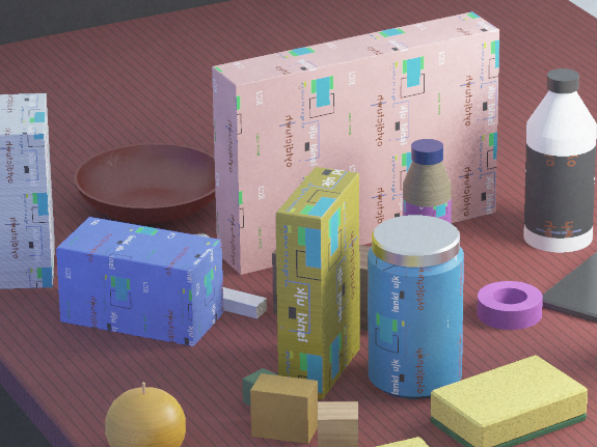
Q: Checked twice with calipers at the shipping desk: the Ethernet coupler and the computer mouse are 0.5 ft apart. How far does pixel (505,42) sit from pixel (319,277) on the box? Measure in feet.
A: 2.7
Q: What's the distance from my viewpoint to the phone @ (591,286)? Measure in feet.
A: 8.9
